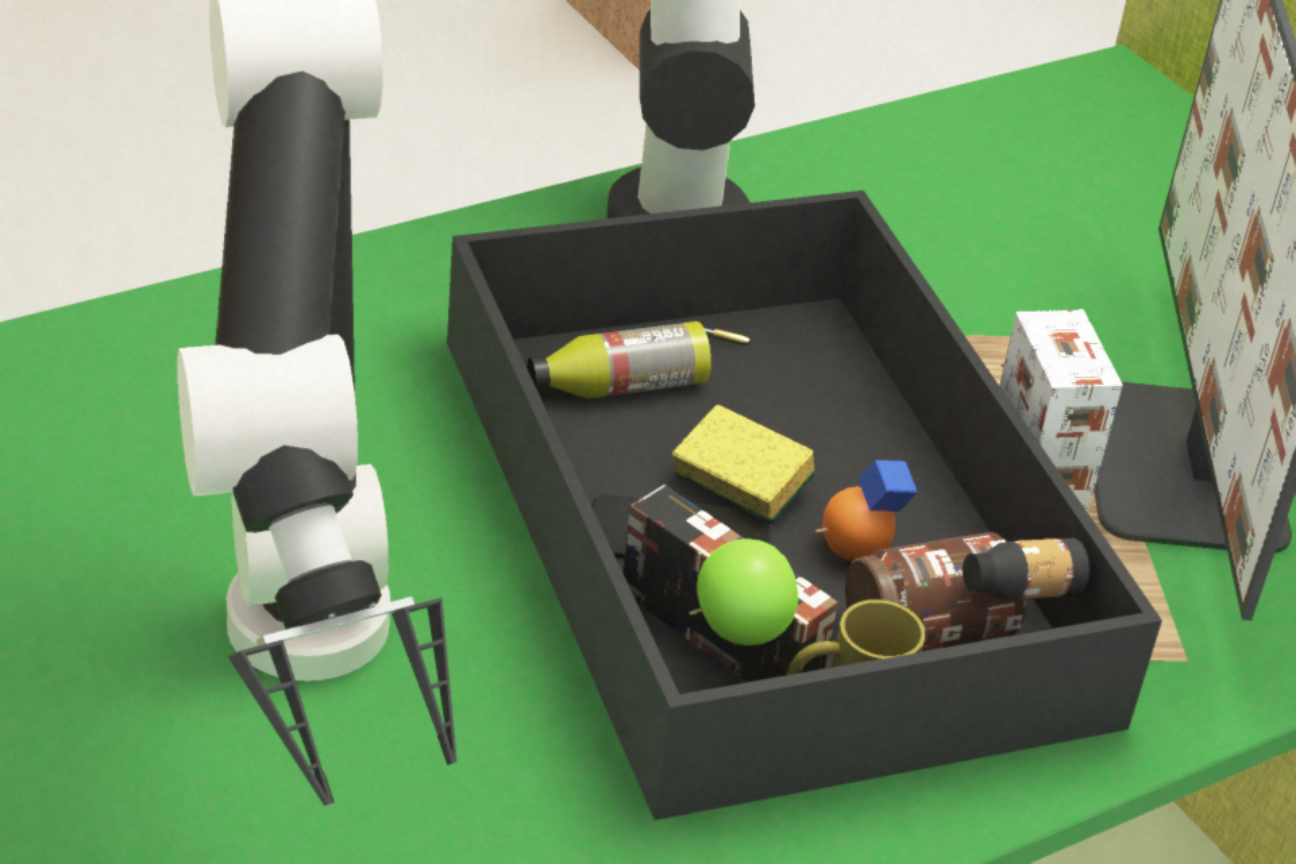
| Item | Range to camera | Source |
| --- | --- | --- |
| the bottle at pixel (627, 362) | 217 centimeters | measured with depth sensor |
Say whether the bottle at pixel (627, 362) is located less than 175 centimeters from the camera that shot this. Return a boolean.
false
